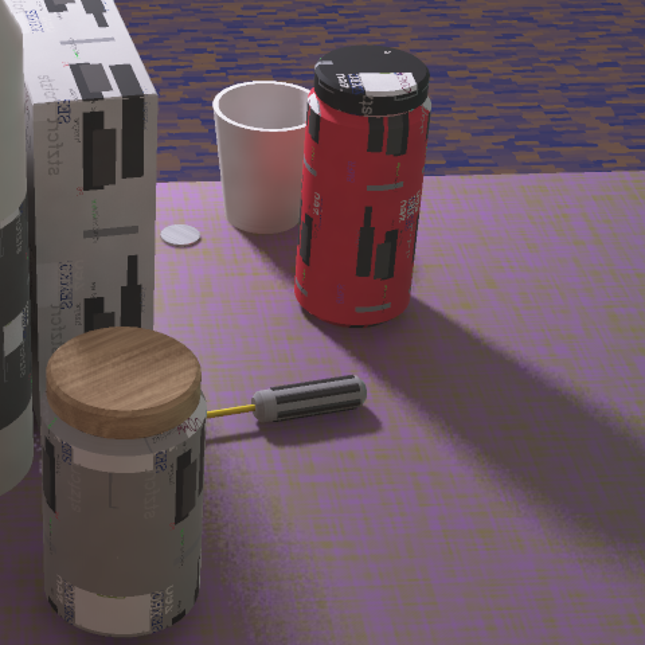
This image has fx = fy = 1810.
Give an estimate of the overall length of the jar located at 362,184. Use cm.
The overall length of the jar located at 362,184 works out to 15.6 cm.
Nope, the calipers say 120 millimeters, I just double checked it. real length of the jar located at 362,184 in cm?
The span of the jar located at 362,184 along its longest direction is 12 cm.
